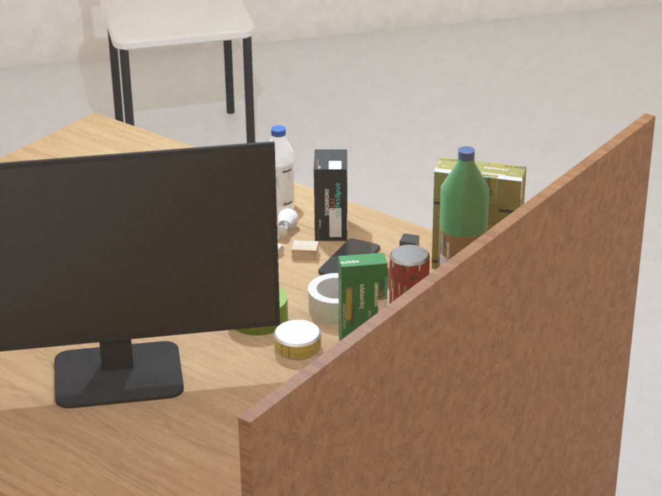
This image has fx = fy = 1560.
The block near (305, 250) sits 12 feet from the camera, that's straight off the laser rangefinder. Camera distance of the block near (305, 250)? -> 12 feet
